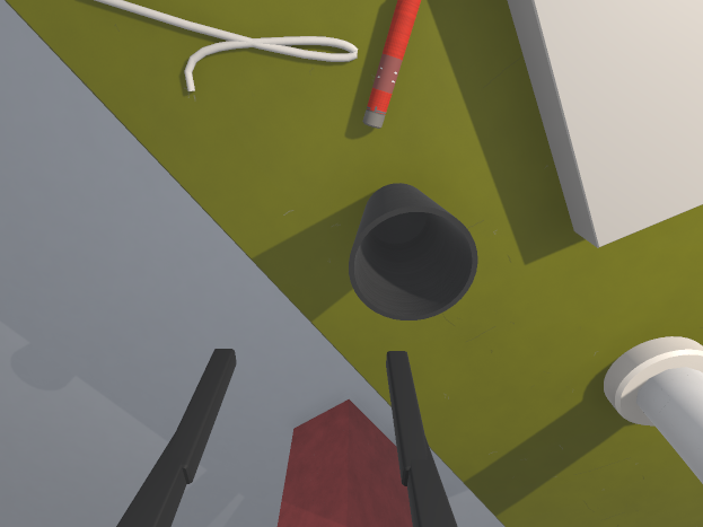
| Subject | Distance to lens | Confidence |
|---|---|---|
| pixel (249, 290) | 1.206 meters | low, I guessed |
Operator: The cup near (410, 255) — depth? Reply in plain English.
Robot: About 0.27 meters from the camera.
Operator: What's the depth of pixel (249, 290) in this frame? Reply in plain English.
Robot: About 1.162 meters.
